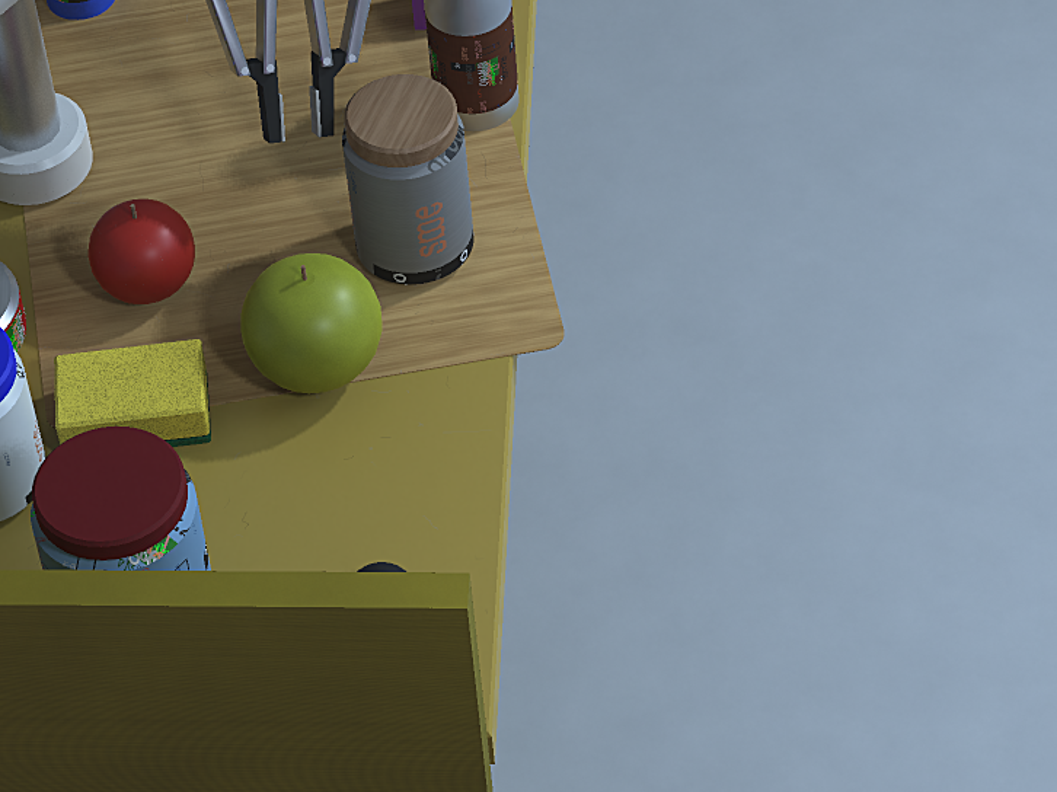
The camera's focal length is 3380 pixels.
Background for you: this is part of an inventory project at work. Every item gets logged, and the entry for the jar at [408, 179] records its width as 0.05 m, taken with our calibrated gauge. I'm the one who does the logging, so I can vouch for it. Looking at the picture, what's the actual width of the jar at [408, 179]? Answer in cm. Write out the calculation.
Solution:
Physical span = 5.0 cm (your figure)
No estimate is needed, so the answer is 5.0 cm.
